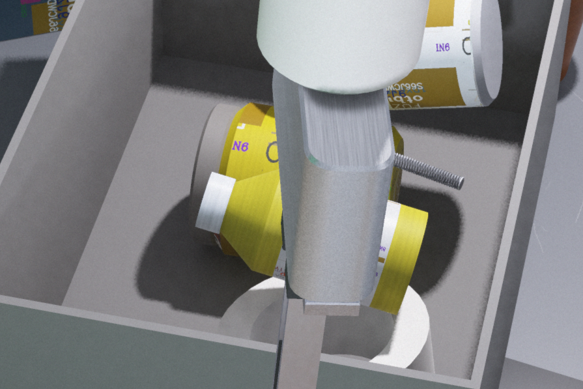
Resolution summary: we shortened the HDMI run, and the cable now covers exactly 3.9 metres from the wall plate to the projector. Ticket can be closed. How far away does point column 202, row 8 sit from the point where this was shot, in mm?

about 1398 mm

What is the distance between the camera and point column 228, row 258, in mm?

about 1305 mm

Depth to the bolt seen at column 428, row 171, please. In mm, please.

about 1222 mm

